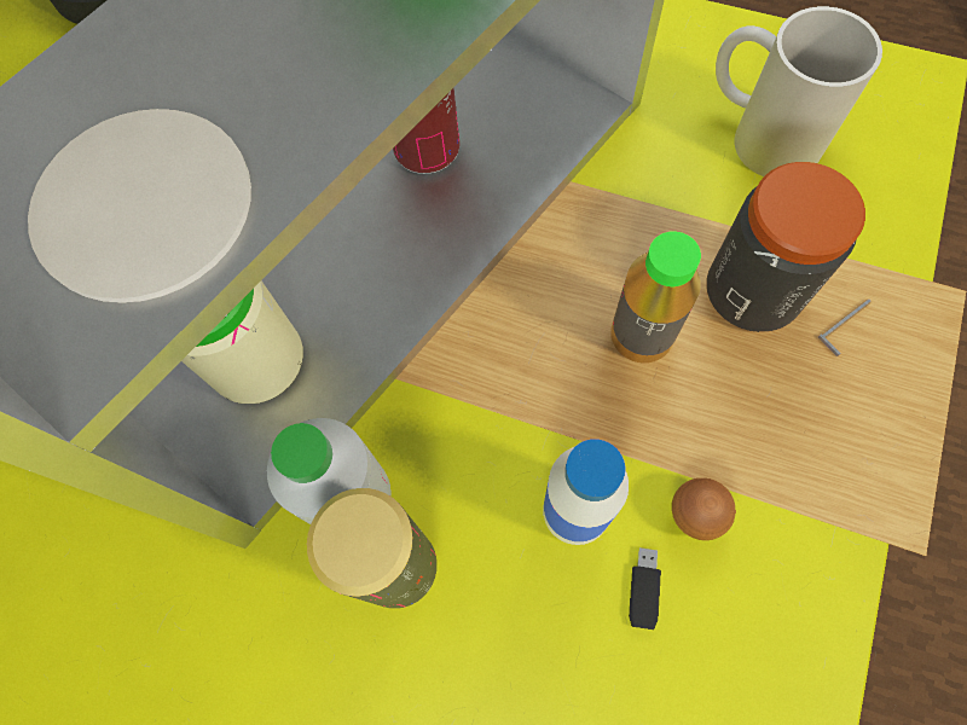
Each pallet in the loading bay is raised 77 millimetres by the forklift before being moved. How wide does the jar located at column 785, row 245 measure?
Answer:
It's about 70 millimetres across.
